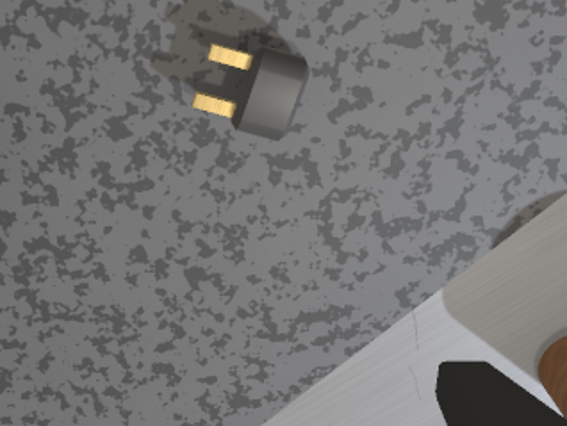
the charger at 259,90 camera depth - 12.4 in
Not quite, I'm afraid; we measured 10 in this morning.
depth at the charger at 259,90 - 10 in
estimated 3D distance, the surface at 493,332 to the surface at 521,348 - 0.6 in
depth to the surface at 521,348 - 13.3 in
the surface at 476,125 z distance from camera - 11.3 in
